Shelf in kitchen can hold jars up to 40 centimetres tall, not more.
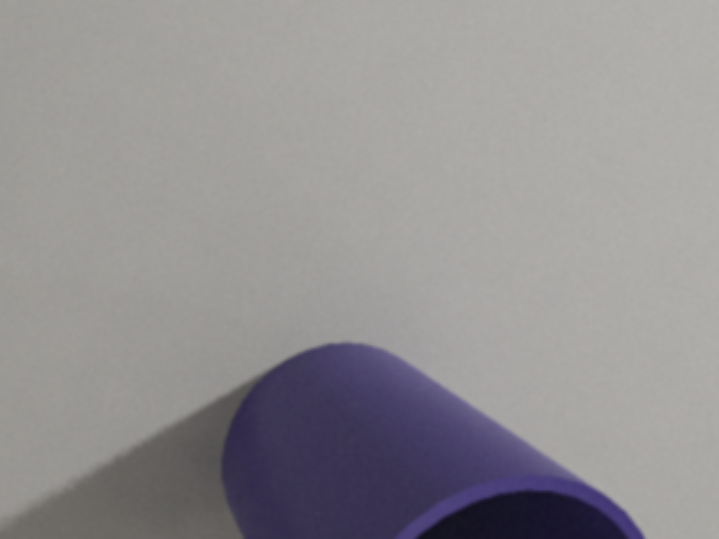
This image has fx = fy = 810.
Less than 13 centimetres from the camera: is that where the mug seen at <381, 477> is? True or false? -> false
